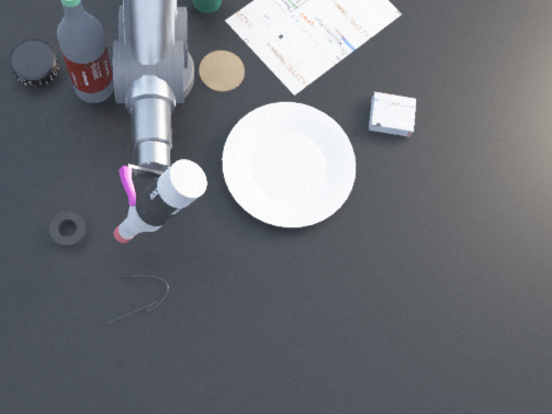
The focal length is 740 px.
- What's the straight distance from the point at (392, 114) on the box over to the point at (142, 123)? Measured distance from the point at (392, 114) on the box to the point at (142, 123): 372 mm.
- 372 mm
